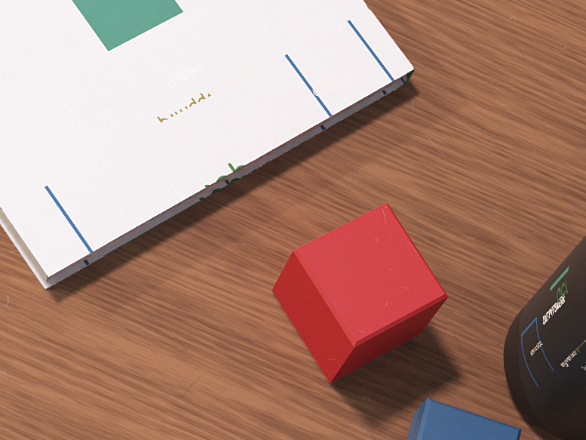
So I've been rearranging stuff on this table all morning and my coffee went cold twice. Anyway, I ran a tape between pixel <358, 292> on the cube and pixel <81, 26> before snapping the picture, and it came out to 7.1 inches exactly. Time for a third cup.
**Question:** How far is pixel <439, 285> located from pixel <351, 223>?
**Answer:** Straight line: 1.8 inches.

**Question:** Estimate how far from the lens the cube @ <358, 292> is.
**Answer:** That's 33.4 inches.

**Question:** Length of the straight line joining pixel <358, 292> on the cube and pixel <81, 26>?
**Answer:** The stated value is 7.1 inches.

